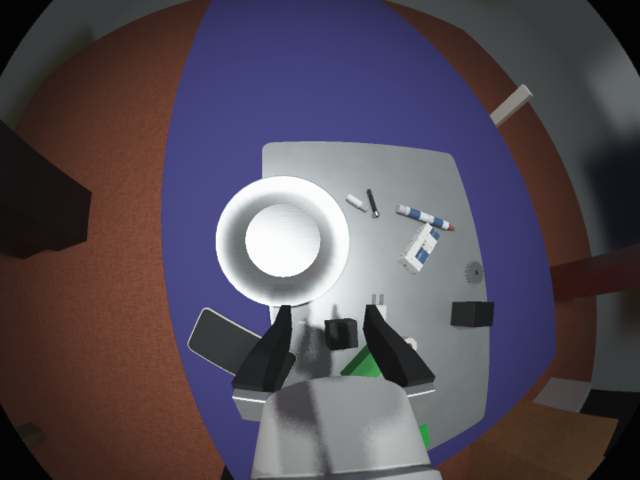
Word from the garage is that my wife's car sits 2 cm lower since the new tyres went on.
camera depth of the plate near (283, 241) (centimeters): 31.8
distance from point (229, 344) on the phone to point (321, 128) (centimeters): 39.2
